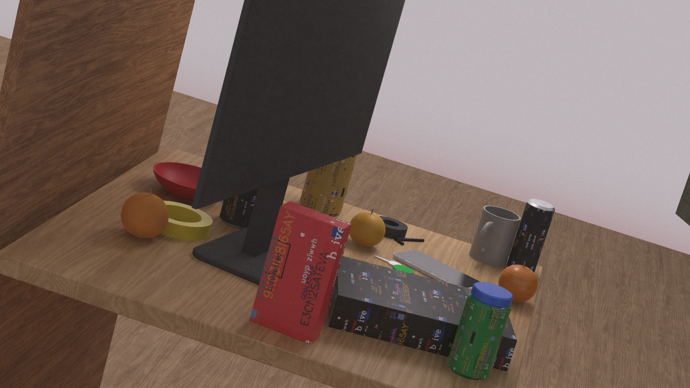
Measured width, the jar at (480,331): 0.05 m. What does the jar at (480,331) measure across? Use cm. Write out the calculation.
True size ~ 5.0 cm (as stated)
Answer: 5.0 cm
